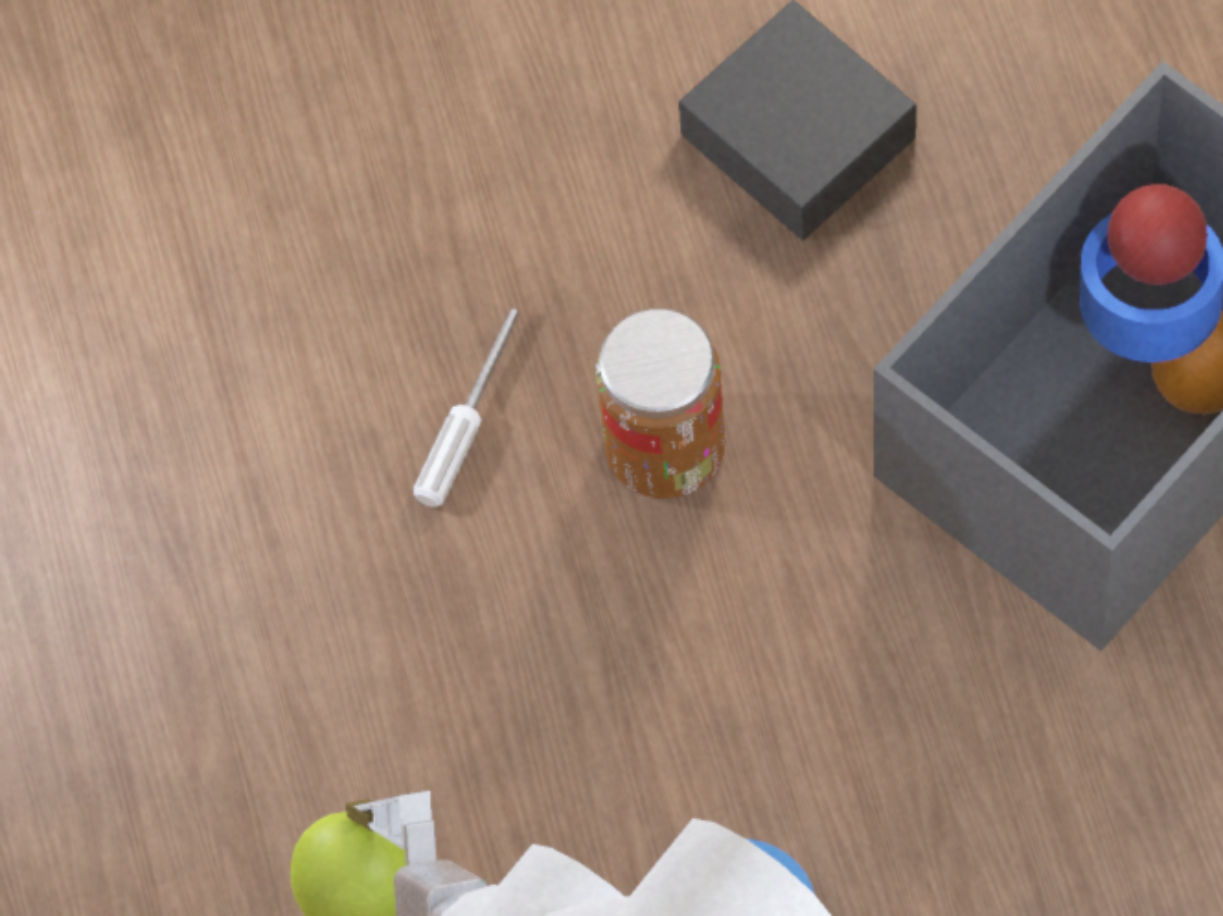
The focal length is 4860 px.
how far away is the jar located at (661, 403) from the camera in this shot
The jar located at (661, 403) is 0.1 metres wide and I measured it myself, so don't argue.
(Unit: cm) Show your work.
True size = 10.0 cm (given)
Edge pixels: (600, 407), (721, 399)
Size in the image = √((721 - 600)² + (407 - 399)²) = 121 px
Depth = focal length · true size / size in the image = 4860 · 10.0 / 121 = 401.7 cm
